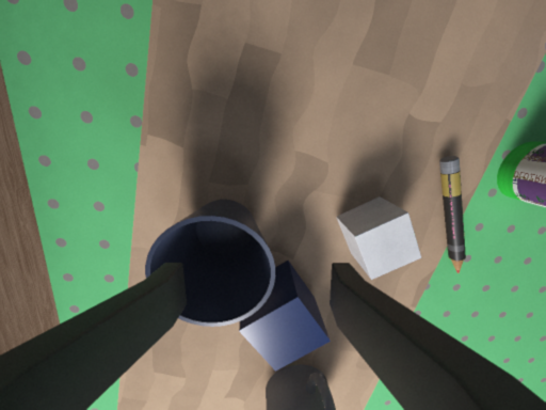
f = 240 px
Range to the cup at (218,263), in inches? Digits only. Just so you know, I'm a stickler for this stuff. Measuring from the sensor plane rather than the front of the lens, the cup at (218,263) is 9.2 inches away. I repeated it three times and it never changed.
9.2
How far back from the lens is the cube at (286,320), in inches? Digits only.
8.2
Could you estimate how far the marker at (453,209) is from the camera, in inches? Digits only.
9.5
